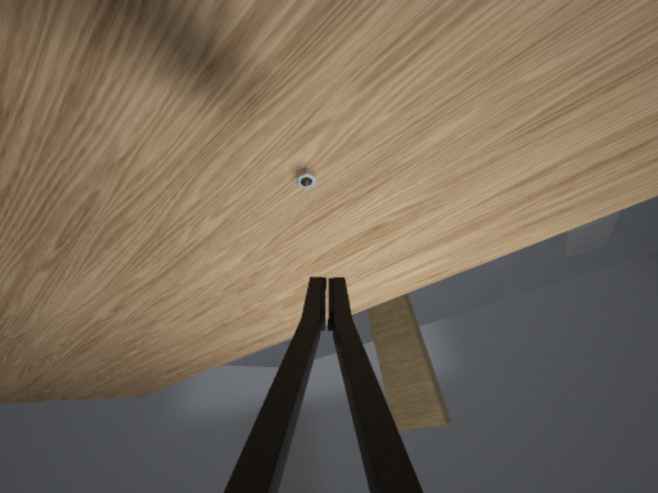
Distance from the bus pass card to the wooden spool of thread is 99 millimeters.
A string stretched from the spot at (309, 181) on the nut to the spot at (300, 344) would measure 127 millimeters.
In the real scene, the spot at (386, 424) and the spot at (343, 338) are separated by 28 millimeters, point to point.
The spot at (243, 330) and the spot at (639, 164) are 525 millimeters apart.
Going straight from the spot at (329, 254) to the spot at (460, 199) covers 138 millimeters.
